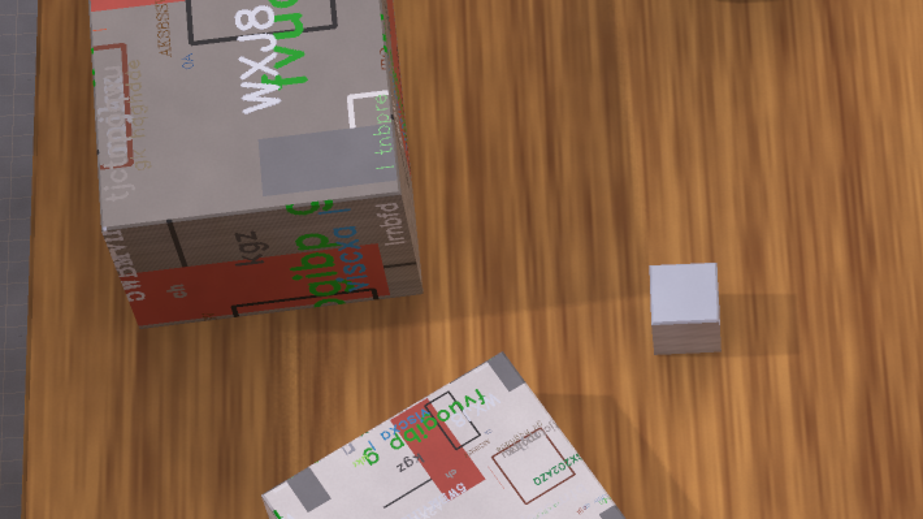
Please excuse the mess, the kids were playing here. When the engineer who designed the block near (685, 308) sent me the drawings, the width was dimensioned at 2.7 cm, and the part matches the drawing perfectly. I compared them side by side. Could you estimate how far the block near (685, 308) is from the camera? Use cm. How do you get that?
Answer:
Actual span: about 2.7 cm (your figure)
Endpoints: (652, 310), (718, 307)
Span in the image = sqrt((718 - 652)^2 + (310 - 307)^2) = 66 px
Focal length: about 3300 px
Depth = focal length * actual span / span in the image = 3300 * 2.7 / 66 = 135.0 cm
